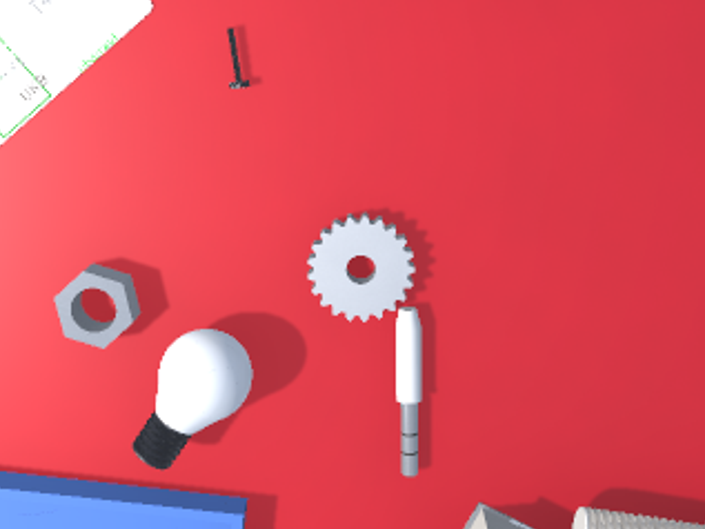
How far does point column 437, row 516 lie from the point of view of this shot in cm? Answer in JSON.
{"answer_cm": 40}
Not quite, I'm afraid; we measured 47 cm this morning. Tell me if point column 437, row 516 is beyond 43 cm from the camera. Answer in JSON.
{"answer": true}
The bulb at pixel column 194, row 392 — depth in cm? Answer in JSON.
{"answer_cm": 42}
